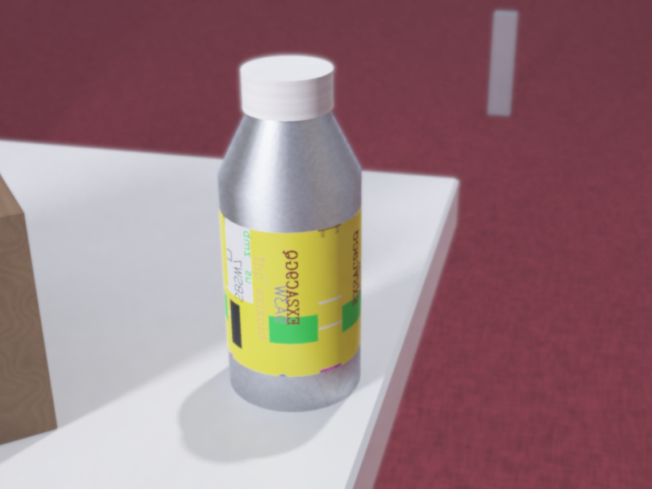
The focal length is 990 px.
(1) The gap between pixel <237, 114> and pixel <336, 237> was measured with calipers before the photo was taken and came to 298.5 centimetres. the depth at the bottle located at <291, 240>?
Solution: around 34.1 centimetres
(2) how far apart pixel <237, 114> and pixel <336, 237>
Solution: 298.5 centimetres
